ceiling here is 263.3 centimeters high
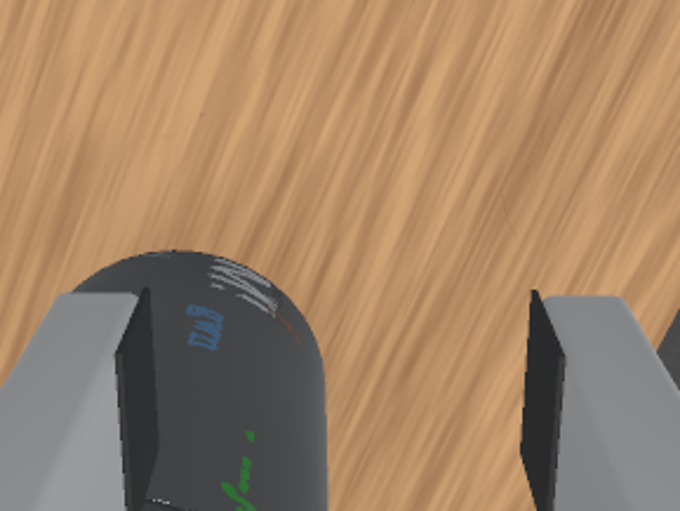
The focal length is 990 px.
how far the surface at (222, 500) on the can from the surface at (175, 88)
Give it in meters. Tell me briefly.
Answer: Around 0.111m.
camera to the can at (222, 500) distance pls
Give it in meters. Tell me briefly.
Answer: The camera is 0.159m from the can at (222, 500).
